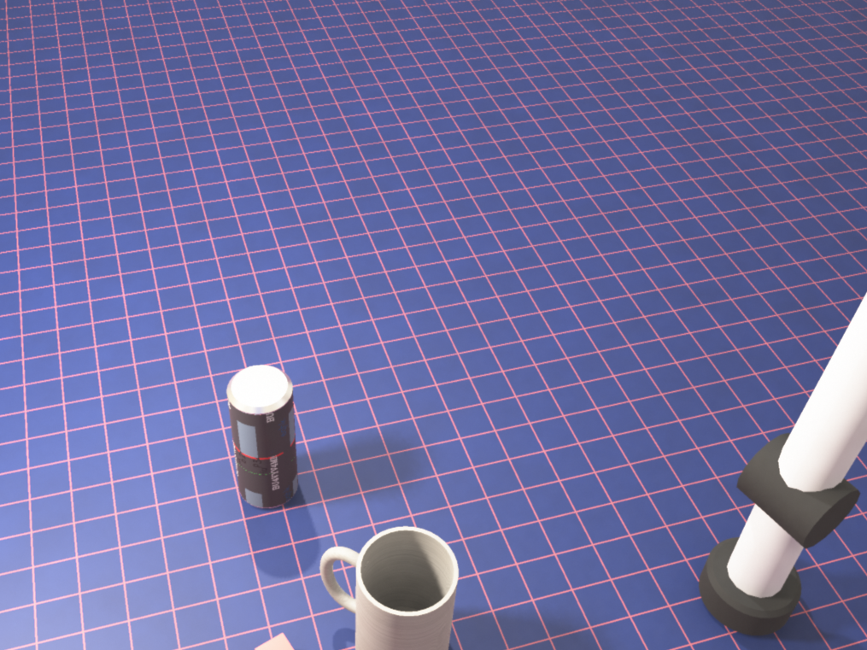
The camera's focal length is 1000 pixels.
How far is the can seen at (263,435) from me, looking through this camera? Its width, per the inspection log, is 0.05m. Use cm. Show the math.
Physical span ≈ 5.0 cm (your figure)
Edge pixels: (232, 438), (294, 435)
Apparent span = √((294 - 232)² + (438 - 435)²) = 62 px
Distance = focal length × physical span / apparent span = 1000 × 5.0 / 62 = 80.6 cm
